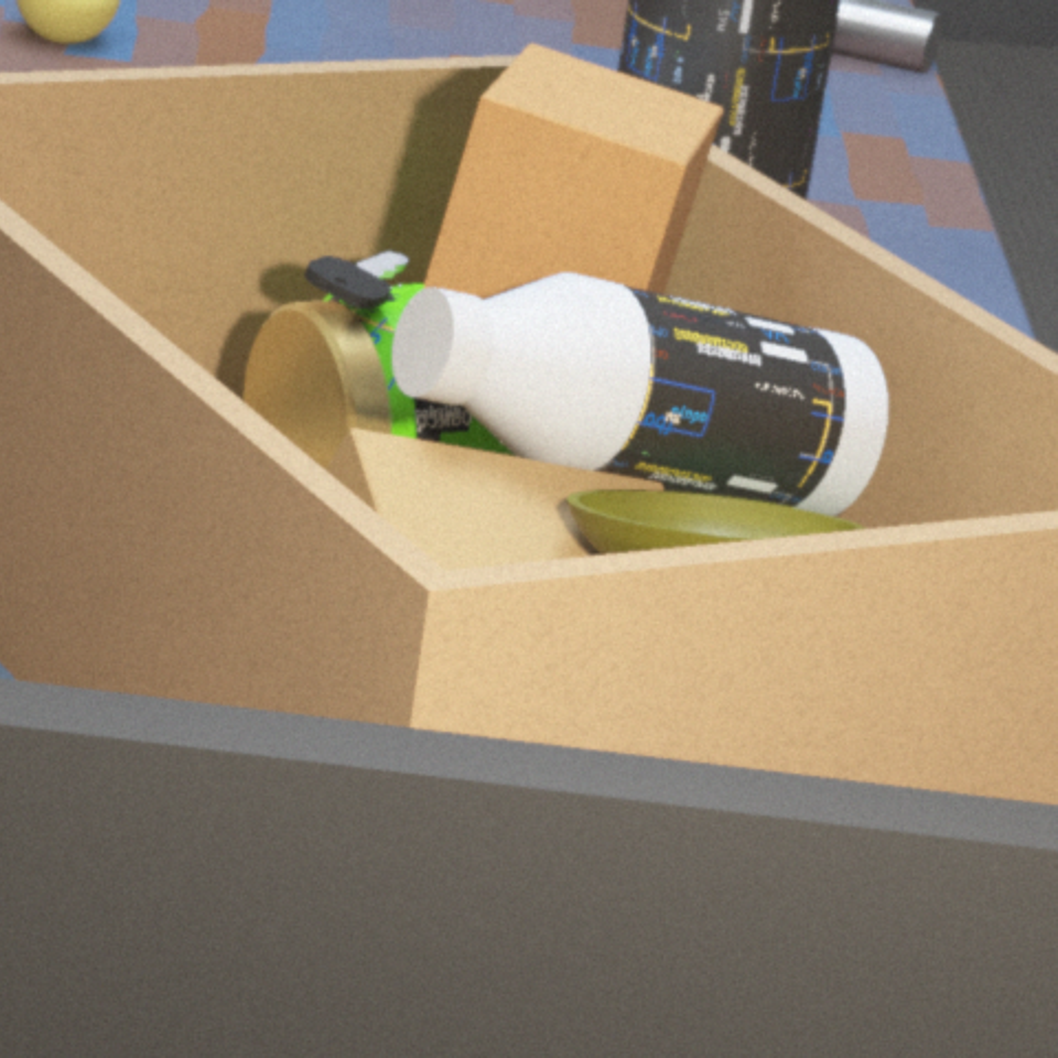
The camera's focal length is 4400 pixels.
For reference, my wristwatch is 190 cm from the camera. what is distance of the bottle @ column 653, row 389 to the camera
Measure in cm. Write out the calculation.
Actual size ≈ 14.7 cm
Endpoints: (395, 331), (883, 442)
Size in the image = √((883 − 395)² + (442 − 331)²) = 500 px
Depth = focal length × actual size / size in the image = 4400 × 14.7 / 500 = 129.4 cm
